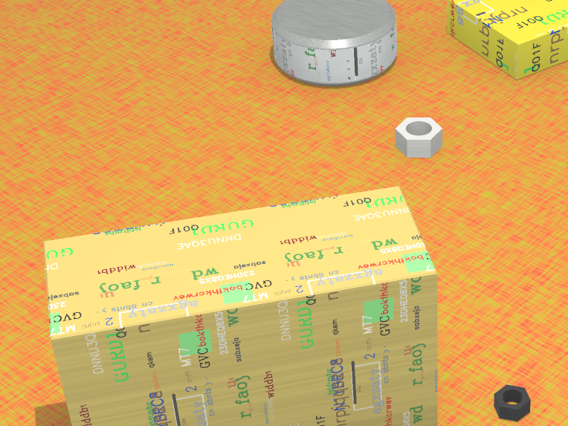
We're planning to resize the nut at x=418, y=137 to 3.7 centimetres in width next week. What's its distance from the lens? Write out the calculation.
True size ≈ 2.9 cm
Edge pixels: (395, 137), (441, 137)
Size in pixels = 441 - 395 = 46 px
Focal length ≈ 1340 px
Depth = focal length · true size / size in pixels = 1340 · 2.9 / 46 = 84.5 cm
